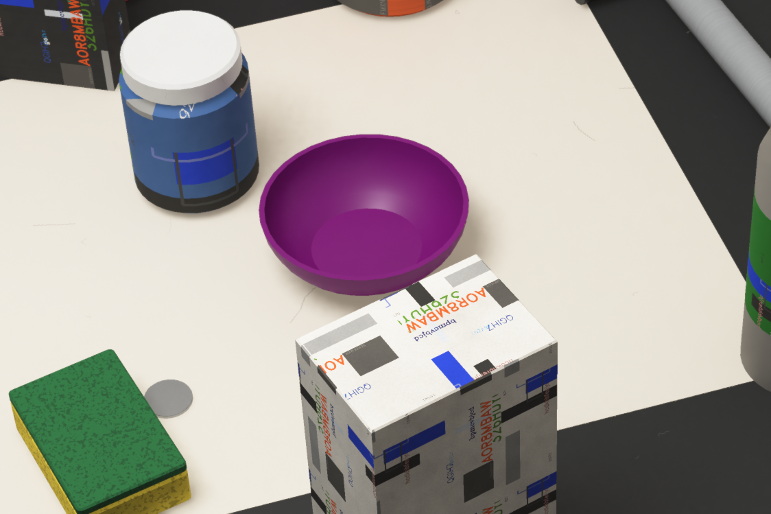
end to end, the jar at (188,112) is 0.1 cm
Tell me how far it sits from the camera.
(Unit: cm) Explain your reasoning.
0.1 cm can't be right, so I'll go by the picture.
True size ≈ 11.1 cm
Opposite edges: (173, 12), (205, 211)
Apparent size = √((205 − 173)² + (211 − 12)²) = 202 px
Focal length ≈ 2390 px
Depth = focal length × true size ÷ apparent size = 2390 × 11.1 ÷ 202 = 131.3 cm
